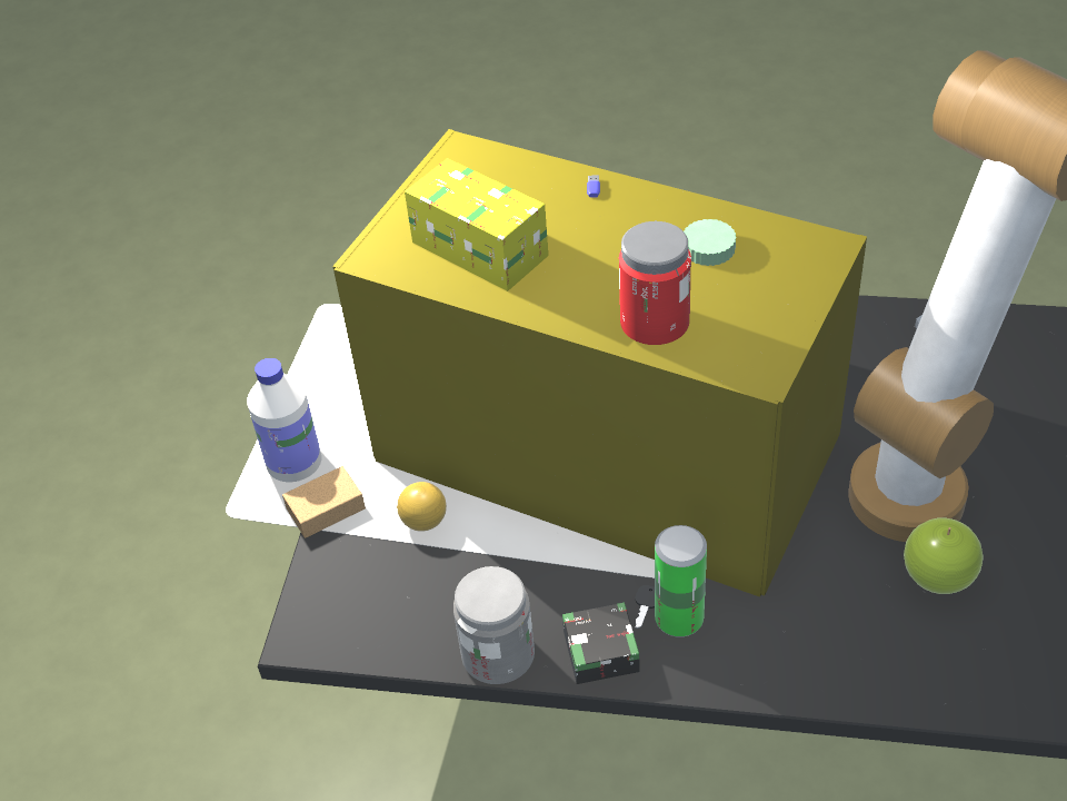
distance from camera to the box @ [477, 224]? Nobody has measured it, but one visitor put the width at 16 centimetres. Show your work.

Physical size: about 9.6 cm
Edges: (456, 264), (497, 181)
Apparent size = sqrt((497 - 456)^2 + (264 - 181)^2) = 93 px
Focal length: about 1460 px
Depth = focal length * physical size / apparent size = 1460 * 9.6 / 93 = 150.7 cm
